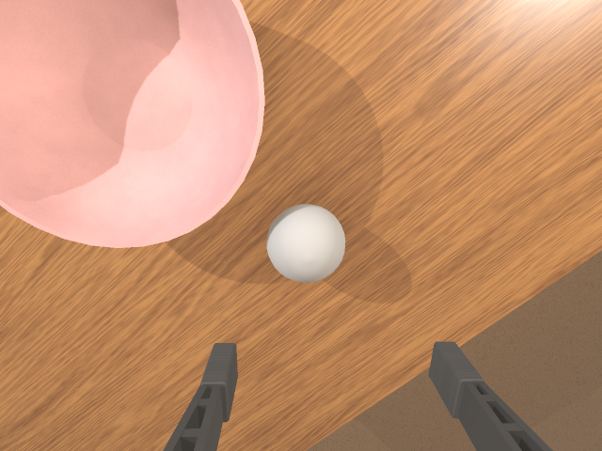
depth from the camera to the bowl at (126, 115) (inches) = 8
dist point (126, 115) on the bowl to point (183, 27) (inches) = 3
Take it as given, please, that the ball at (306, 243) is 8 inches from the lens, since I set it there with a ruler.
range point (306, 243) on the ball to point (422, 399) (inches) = 67
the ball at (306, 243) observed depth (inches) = 8
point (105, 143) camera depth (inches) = 9
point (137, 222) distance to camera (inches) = 8
